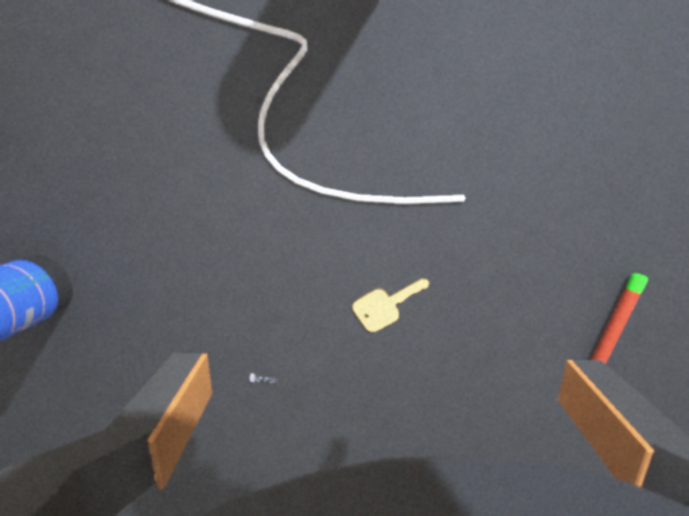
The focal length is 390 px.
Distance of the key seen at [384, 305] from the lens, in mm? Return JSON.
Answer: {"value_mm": 285}
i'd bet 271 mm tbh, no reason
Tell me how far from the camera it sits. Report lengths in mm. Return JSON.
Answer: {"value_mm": 285}
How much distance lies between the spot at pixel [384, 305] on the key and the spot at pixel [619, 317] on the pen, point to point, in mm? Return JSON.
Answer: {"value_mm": 153}
